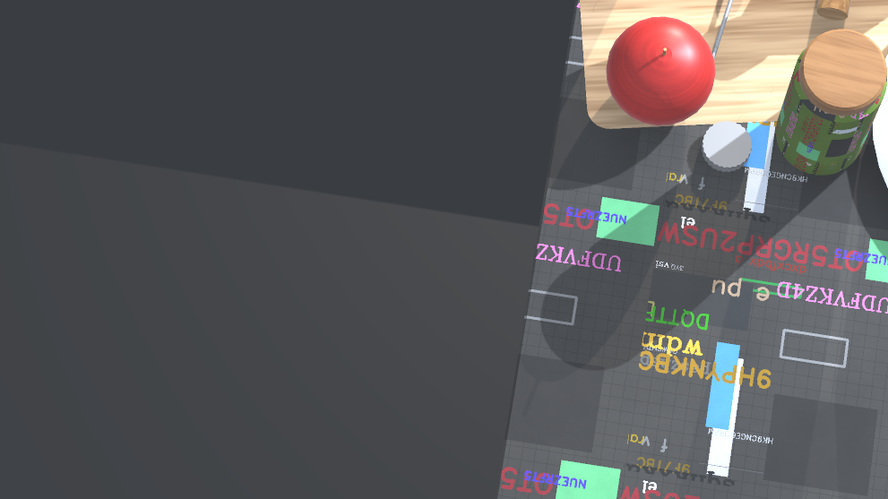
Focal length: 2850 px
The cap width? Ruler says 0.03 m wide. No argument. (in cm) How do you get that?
Actual span = 3.0 cm (as stated)
So the width is 3.0 cm.
